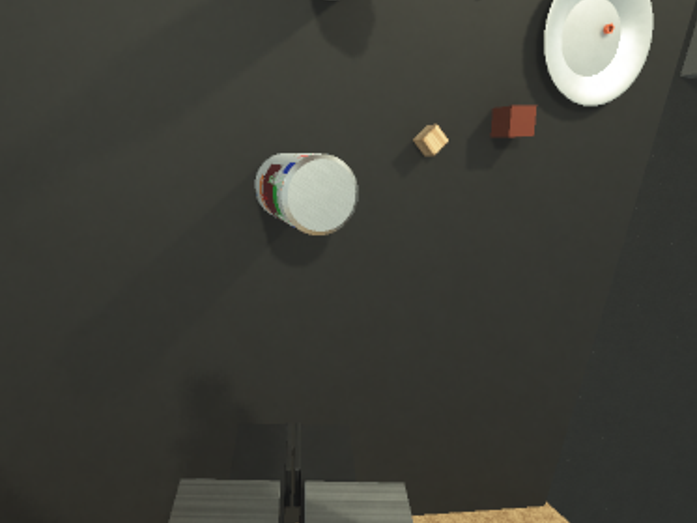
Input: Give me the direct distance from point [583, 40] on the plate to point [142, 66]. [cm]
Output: 48.4 cm
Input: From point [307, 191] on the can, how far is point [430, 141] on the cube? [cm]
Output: 19.7 cm
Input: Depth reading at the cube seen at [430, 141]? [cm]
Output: 53.9 cm
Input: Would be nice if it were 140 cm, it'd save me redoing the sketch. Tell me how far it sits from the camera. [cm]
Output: 53.9 cm
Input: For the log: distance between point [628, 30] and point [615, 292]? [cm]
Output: 141.9 cm
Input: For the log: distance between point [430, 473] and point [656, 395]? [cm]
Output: 177.1 cm
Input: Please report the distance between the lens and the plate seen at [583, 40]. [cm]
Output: 60.3 cm
